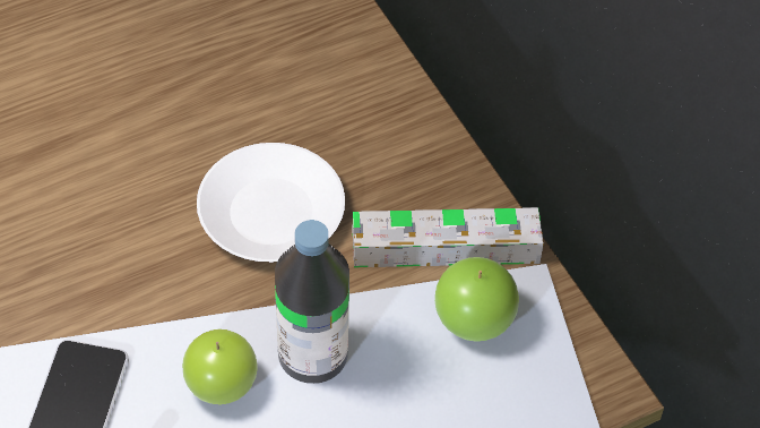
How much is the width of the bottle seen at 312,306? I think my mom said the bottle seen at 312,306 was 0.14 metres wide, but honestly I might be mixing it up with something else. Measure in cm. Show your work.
Depth ≈ 146.9 cm
Endpoints: (276, 301), (348, 301)
Span in pixels = 348 - 276 = 72 px
Focal length ≈ 1620 px
Actual span = depth * span in pixels / focal length = 146.9 * 72 / 1620 = 6.5 cm
